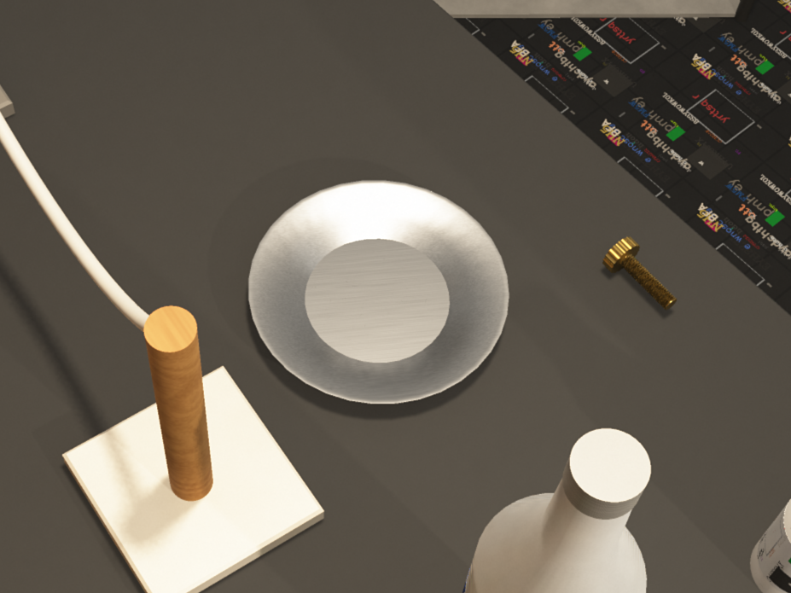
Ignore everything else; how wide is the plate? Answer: ~16 centimeters.
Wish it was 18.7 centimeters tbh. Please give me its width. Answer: ~16 centimeters.
